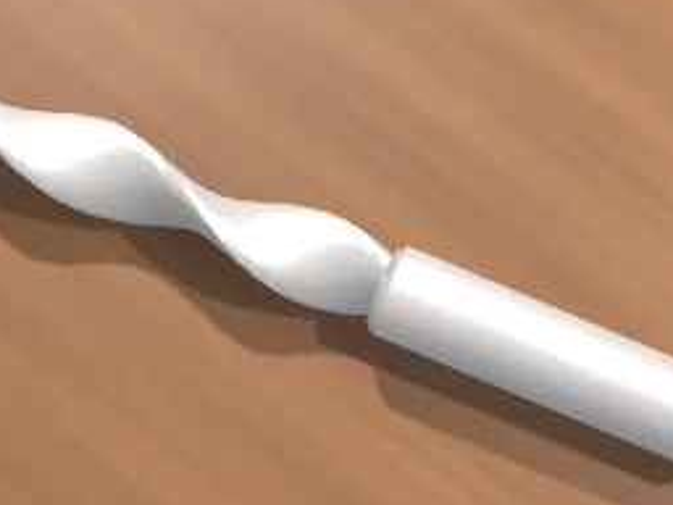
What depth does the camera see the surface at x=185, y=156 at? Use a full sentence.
Seen from the camera, the surface at x=185, y=156 lies at a depth of 14.5 cm.
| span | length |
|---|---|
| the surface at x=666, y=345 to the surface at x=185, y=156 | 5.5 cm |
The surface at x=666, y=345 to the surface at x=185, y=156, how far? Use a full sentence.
In the real scene, the surface at x=666, y=345 and the surface at x=185, y=156 are separated by 5.5 cm, point to point.
